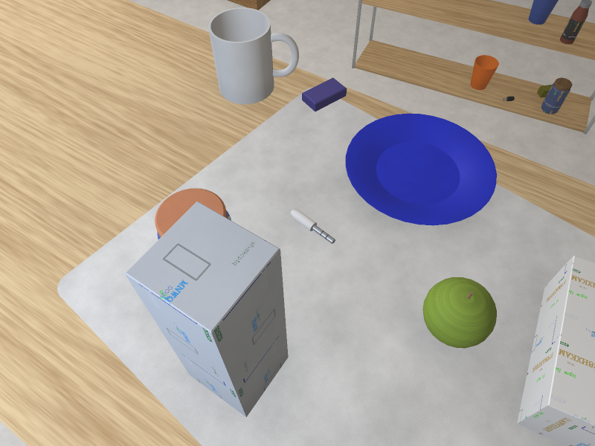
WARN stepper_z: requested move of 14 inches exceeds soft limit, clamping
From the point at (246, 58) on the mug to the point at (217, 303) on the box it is 17 inches.
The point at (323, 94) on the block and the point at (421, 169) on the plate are 7 inches apart.
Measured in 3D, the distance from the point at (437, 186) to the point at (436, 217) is 2 inches.
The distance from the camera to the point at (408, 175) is 23 inches.
